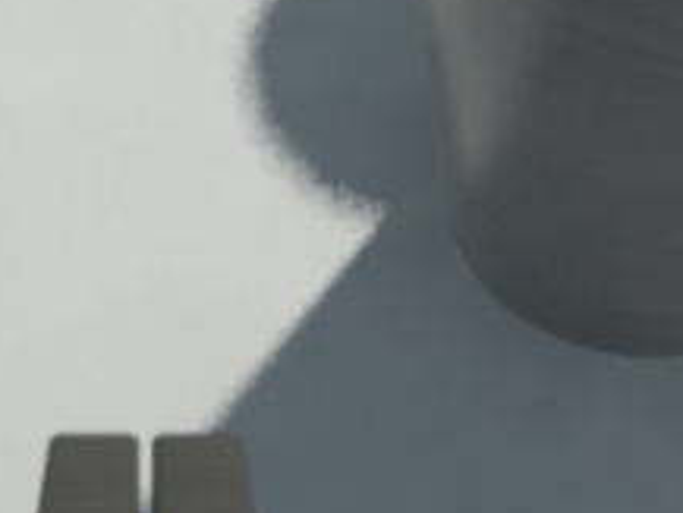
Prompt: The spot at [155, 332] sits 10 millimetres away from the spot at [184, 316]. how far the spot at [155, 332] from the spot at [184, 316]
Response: 10 millimetres.

